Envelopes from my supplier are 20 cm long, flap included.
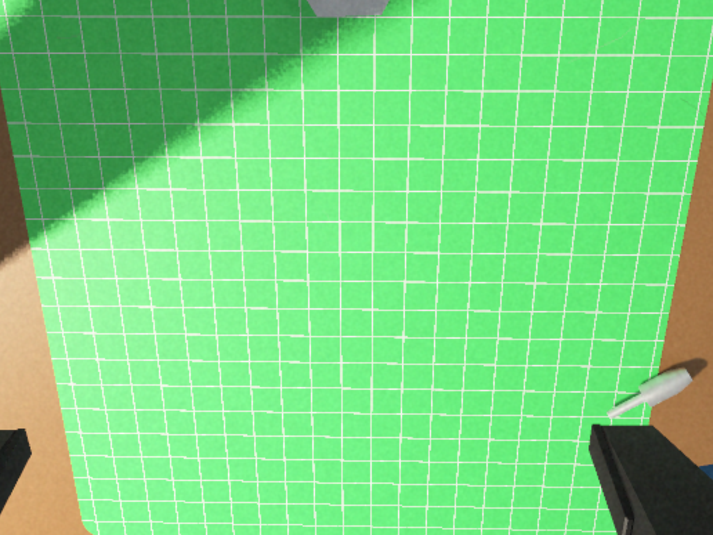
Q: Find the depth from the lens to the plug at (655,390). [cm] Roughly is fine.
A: 37 cm.
